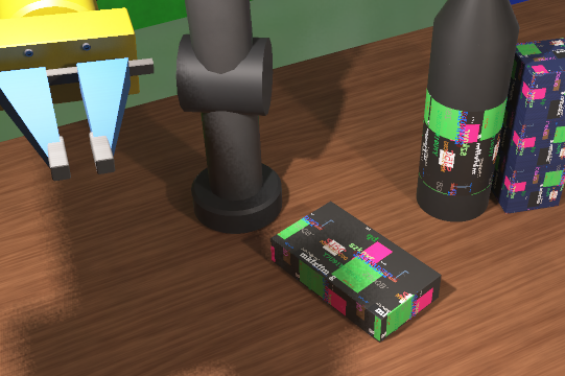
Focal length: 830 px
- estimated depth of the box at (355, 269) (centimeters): 87.1
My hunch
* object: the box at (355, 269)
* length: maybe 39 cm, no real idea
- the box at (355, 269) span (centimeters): 17
